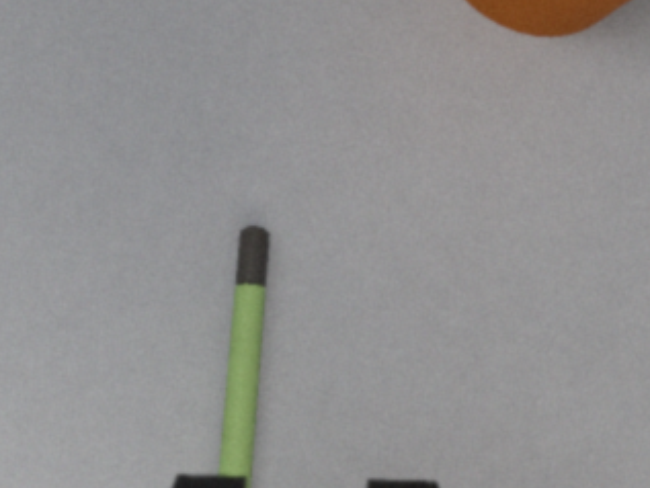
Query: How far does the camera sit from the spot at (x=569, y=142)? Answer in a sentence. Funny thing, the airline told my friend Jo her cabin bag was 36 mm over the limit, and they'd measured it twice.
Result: The spot at (x=569, y=142) sits about 233 mm away.
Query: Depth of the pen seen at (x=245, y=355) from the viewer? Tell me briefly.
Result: Roughly 188 mm.
